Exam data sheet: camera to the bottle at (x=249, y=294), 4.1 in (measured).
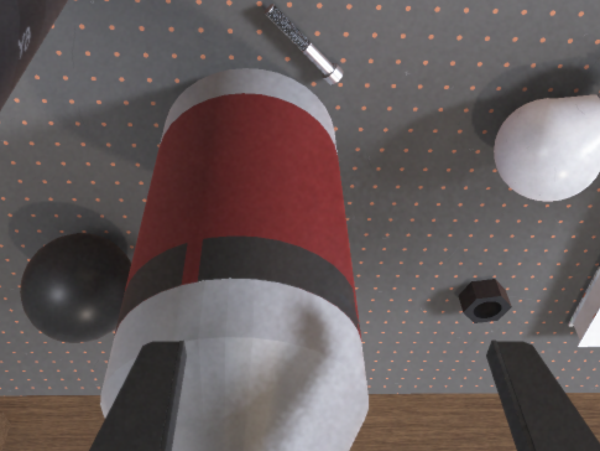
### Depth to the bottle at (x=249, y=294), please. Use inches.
4.1 in

